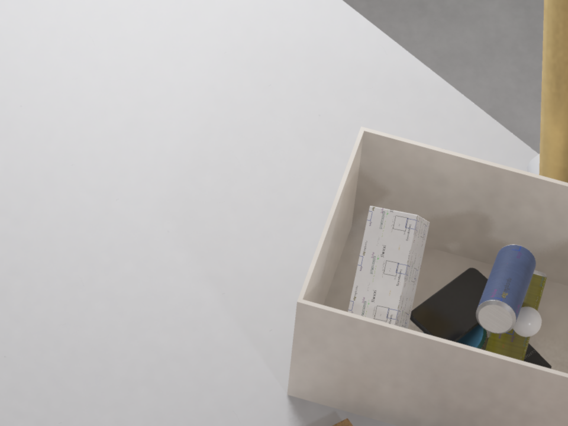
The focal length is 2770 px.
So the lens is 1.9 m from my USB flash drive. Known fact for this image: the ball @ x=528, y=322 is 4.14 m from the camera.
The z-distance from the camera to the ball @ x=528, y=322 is 4.14 m.
